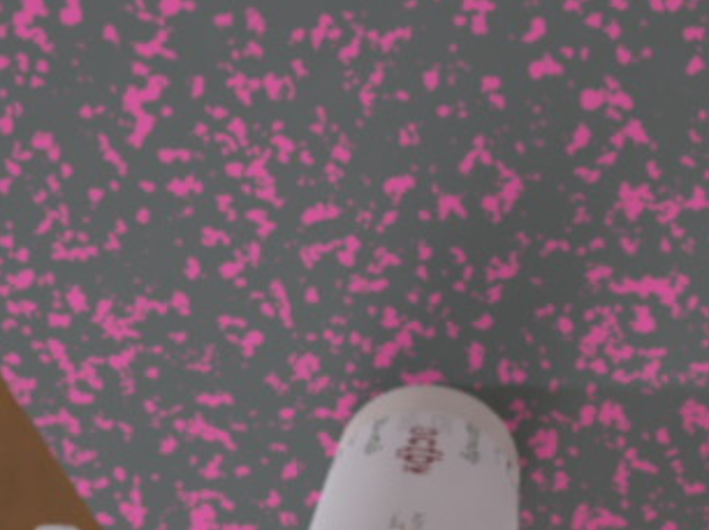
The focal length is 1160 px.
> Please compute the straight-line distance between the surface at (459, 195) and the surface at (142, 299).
My estimate is 0.078m.
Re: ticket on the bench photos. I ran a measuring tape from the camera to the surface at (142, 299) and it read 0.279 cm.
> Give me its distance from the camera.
I think there's been a mix-up: it looks like 0.279m, not 0.279 cm.
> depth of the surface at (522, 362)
It's roughly 0.27m from the lens.
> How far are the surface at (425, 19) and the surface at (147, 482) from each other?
Straight line: 0.133m.
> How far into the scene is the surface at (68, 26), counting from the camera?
About 0.262m.
